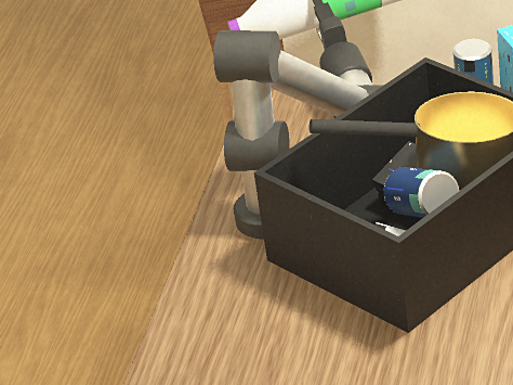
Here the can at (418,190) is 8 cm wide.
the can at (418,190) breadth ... 8 cm
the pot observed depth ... 365 cm
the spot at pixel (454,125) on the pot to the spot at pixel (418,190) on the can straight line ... 27 cm
